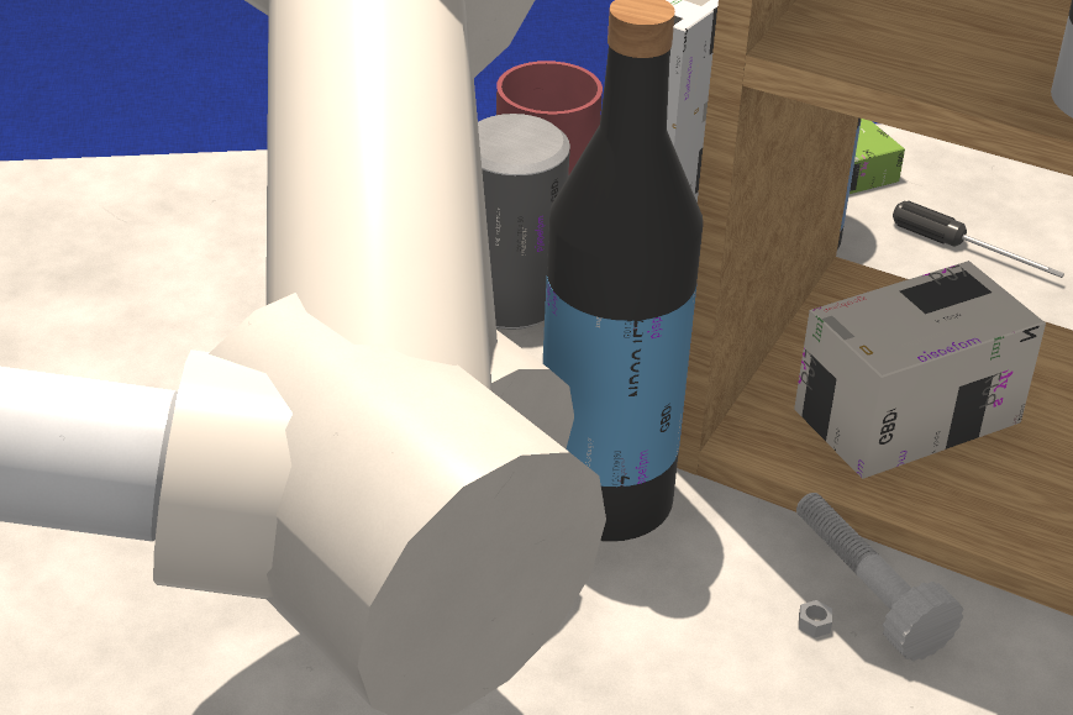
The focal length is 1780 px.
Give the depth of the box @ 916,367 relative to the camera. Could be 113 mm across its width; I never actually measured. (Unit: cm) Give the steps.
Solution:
Actual size ≈ 9.5 cm
Endpoints: (891, 285), (948, 447)
Size in the image = √((948 − 891)² + (447 − 285)²) = 172 px
Distance = focal length × actual size ÷ size in the image = 1780 × 9.5 ÷ 172 = 98.3 cm
